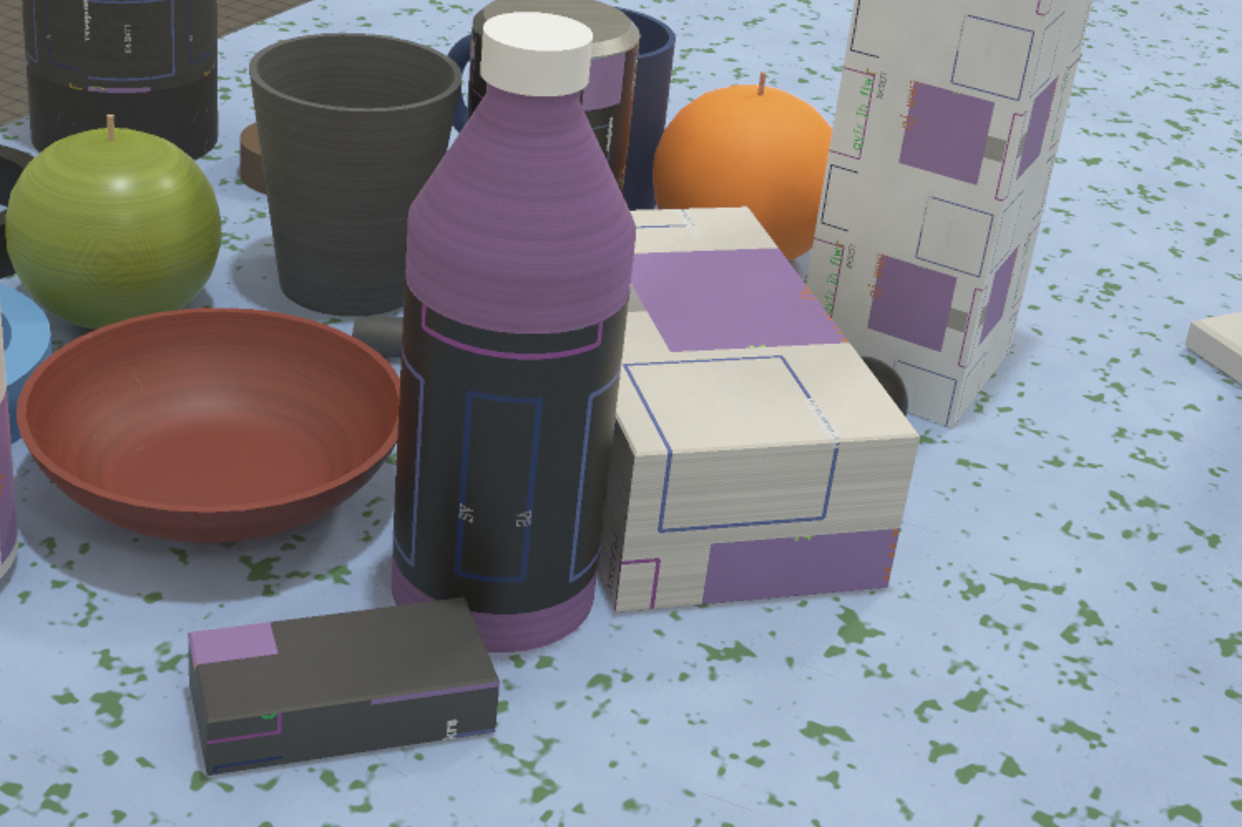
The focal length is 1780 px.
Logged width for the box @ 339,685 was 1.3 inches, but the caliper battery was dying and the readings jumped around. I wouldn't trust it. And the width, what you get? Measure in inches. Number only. 1.6
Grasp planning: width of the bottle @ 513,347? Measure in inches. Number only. 2.5
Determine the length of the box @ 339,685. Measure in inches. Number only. 3.3
